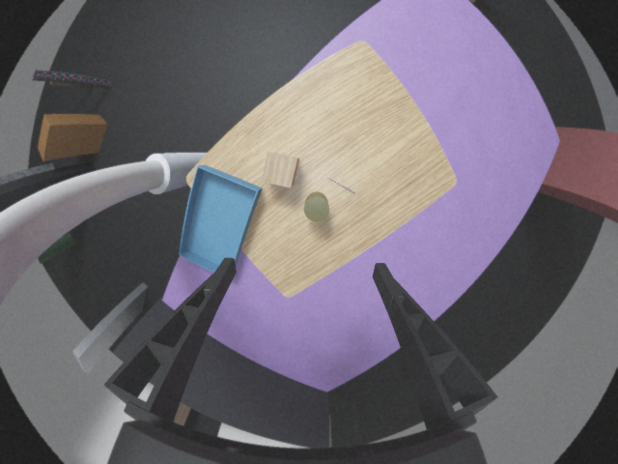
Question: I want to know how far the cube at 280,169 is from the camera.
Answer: 32.2 cm

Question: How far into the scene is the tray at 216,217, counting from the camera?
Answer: 40.2 cm

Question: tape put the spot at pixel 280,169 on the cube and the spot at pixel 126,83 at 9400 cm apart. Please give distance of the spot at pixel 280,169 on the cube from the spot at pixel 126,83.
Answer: It looks closer to 183.6 cm, so I'd double-check that 9400 cm.

